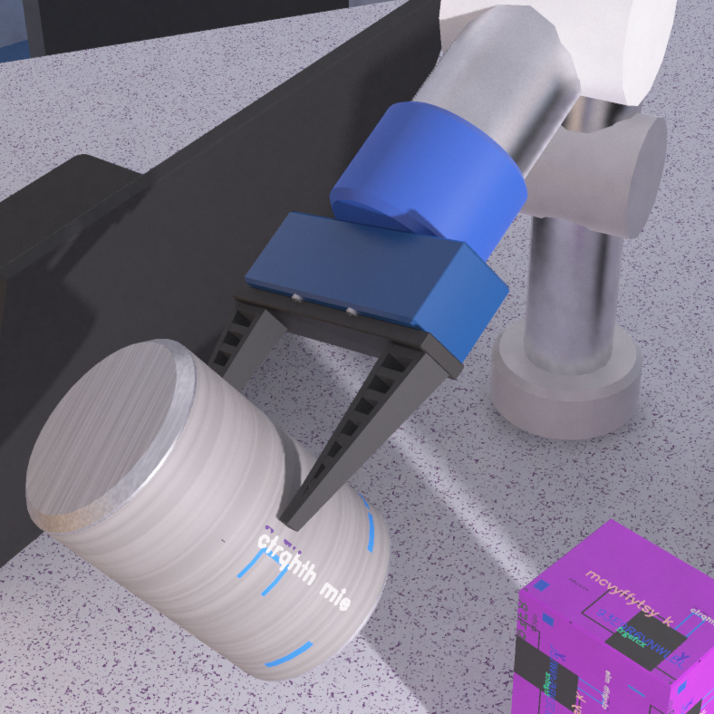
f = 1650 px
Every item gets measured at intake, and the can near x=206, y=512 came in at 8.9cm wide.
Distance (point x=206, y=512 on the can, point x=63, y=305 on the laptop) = 29.1cm
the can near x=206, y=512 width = 8.9cm
